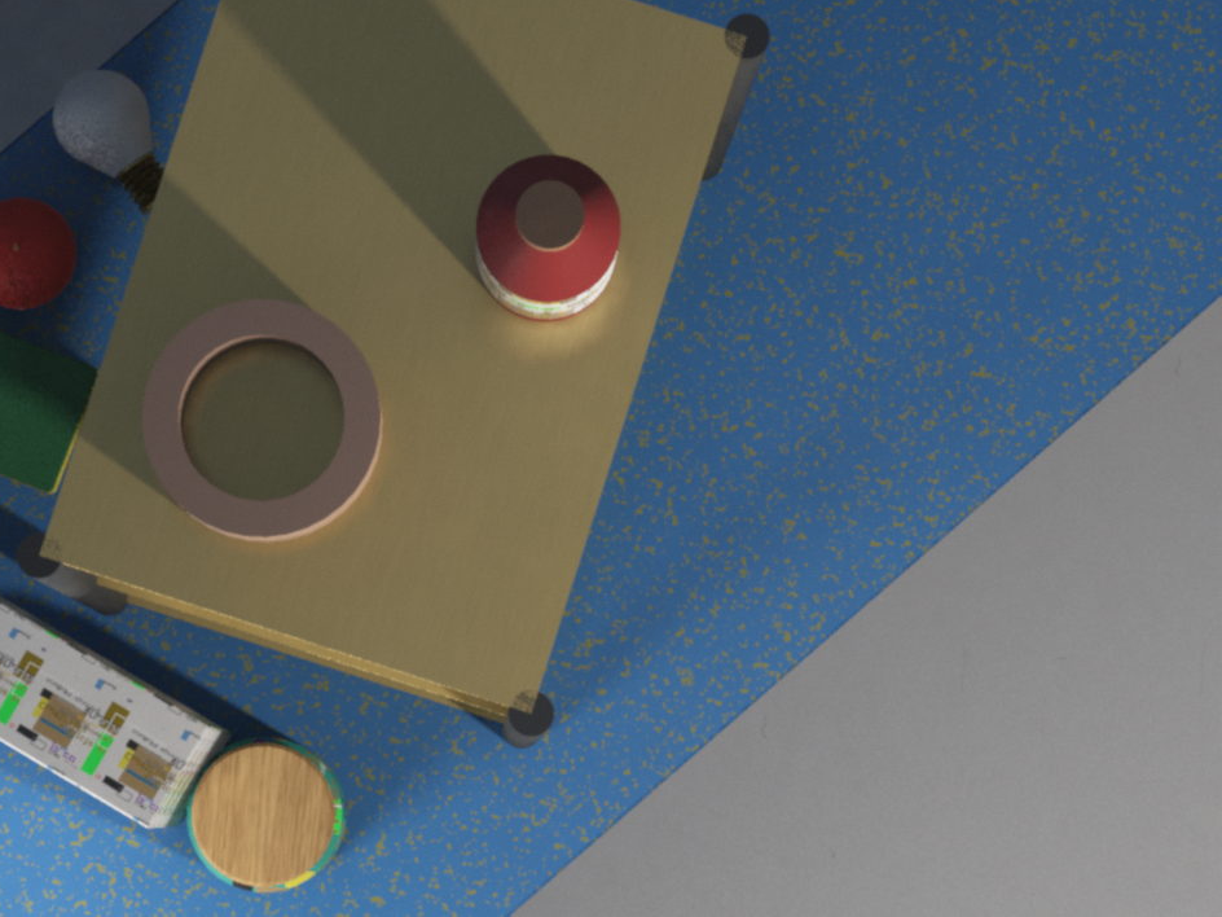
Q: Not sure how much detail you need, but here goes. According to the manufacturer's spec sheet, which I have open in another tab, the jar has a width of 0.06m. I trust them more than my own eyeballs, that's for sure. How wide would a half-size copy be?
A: 0.03m.
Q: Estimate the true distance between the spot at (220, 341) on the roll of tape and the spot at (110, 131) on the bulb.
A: 0.4m.
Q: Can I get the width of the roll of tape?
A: 0.08m.
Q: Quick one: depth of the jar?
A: 2.24m.
